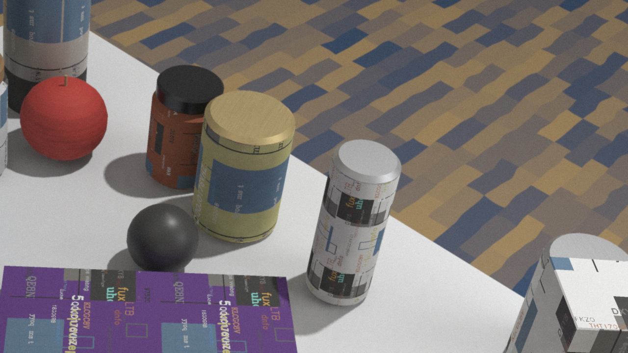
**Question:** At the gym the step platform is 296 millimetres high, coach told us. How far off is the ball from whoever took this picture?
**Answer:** about 881 millimetres

